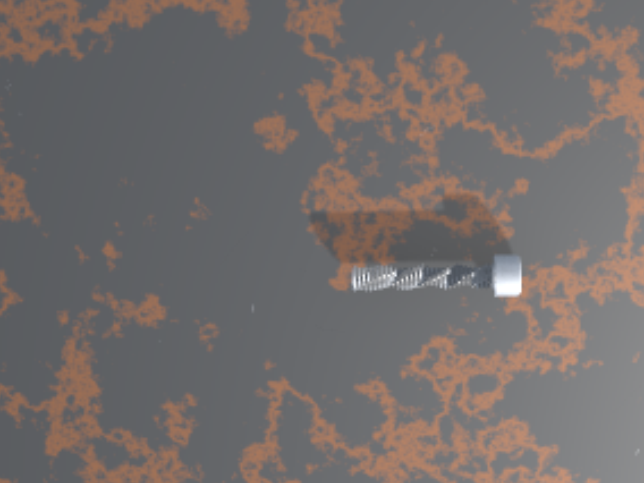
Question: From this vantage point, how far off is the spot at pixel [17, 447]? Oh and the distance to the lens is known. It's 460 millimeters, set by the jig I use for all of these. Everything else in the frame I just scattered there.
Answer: 460 millimeters

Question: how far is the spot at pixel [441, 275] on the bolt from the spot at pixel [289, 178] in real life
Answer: 81 millimeters

